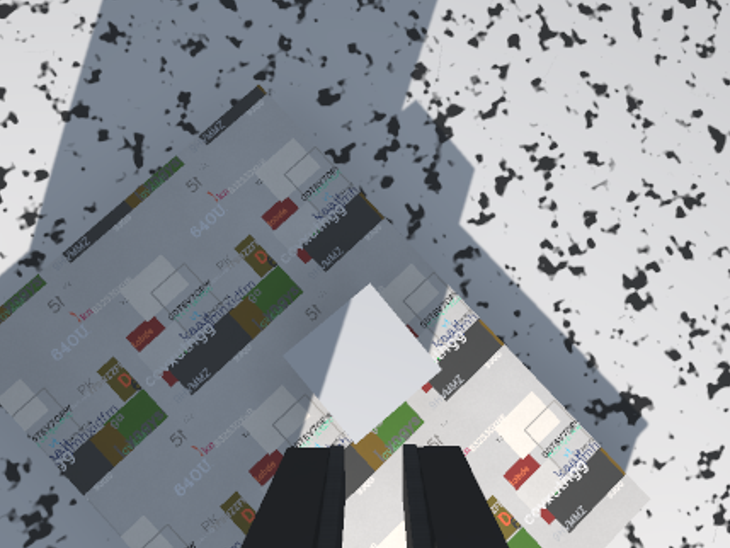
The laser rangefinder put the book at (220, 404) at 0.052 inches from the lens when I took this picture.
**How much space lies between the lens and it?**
I think there's been a mix-up: it looks like 8.7 inches, not 0.052 inches.

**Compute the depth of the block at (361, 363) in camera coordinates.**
Depth: 7.5 inches.

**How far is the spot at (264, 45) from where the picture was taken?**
About 10 inches.

